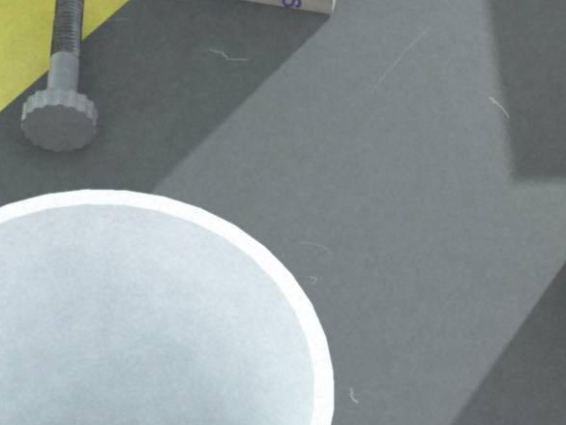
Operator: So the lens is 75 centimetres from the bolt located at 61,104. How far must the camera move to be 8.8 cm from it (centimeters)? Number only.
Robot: 66.2
